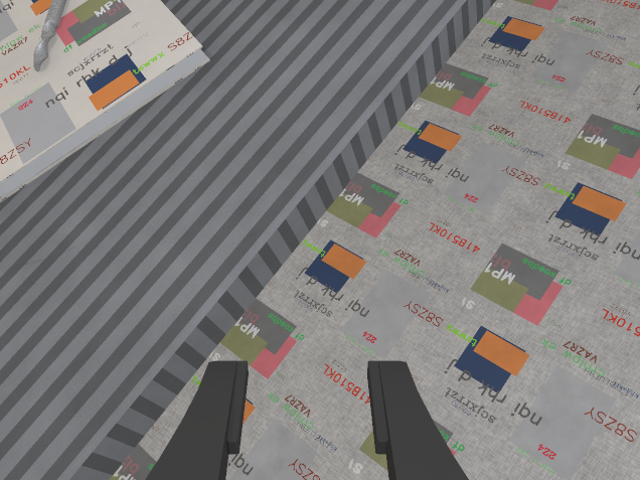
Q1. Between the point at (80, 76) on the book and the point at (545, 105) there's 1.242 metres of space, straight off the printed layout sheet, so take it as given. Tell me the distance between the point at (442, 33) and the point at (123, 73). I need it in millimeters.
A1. Roughly 195 mm

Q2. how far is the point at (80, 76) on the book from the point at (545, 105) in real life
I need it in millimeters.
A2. 1242 mm

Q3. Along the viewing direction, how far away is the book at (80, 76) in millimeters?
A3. Roughly 388 mm

